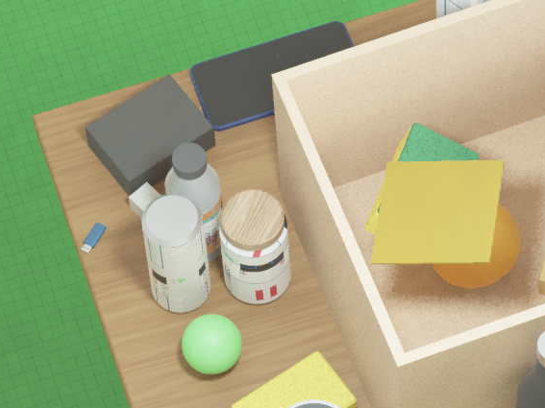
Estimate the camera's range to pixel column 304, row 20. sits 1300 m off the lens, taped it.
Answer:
Roughly 4.56 m. The 1300 m figure must have the wrong number or unit.
